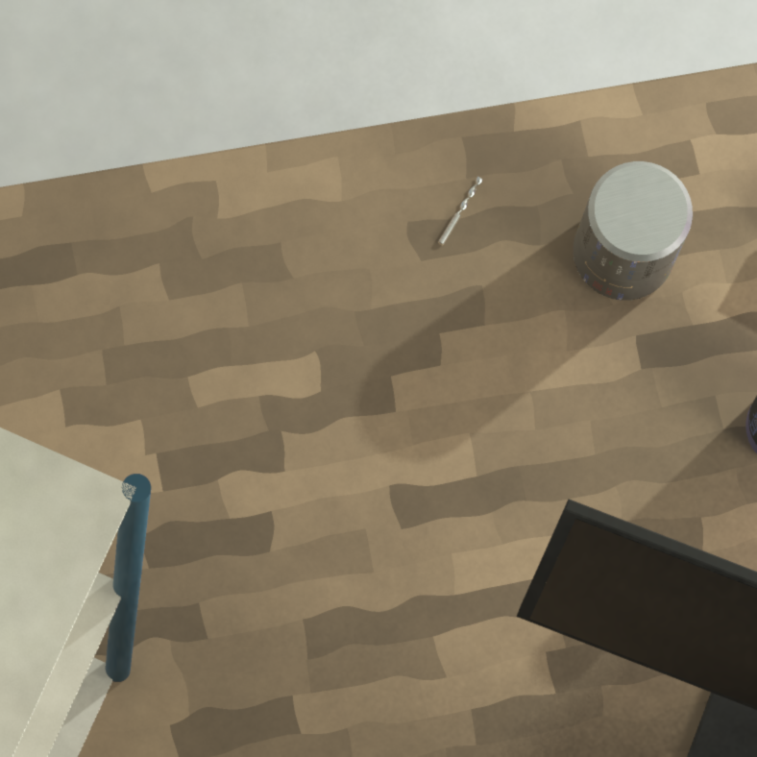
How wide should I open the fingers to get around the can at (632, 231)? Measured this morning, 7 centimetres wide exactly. 7 centimetres
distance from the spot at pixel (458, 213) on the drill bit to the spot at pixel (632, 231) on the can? 16 centimetres
